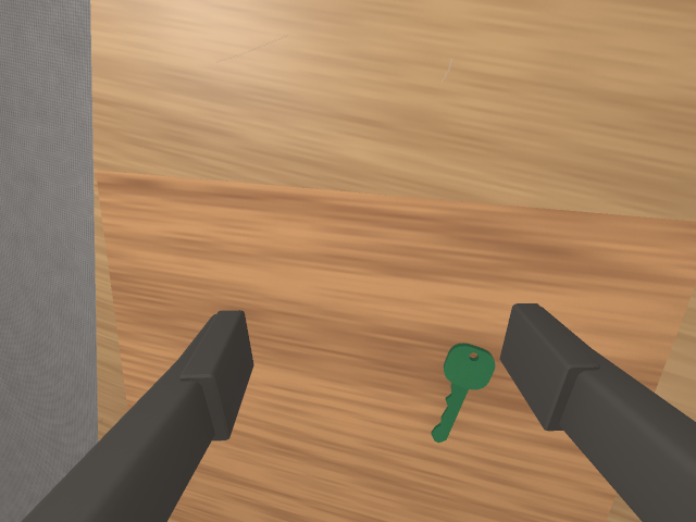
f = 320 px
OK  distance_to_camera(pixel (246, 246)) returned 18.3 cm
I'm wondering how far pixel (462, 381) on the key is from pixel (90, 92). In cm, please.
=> ~134.6 cm.
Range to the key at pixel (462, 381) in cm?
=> ~16.9 cm.
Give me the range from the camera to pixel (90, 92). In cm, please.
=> ~101.7 cm.
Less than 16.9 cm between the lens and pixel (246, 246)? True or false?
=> False.
